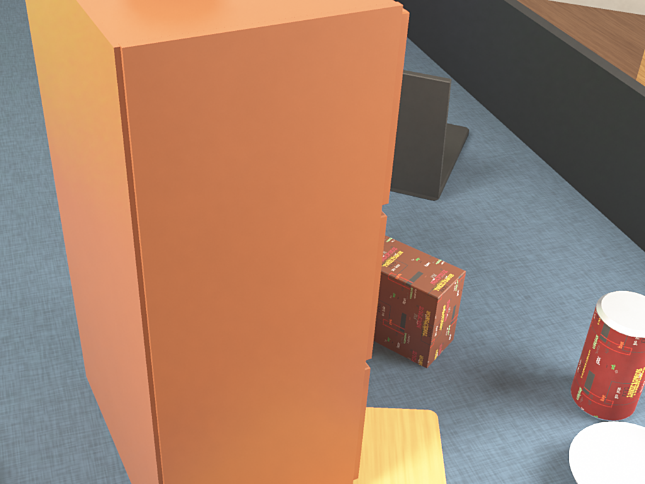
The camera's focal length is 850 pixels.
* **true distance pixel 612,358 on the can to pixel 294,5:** 49.9 centimeters.
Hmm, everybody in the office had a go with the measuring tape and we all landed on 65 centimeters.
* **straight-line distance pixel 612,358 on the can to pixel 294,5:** 65 centimeters.
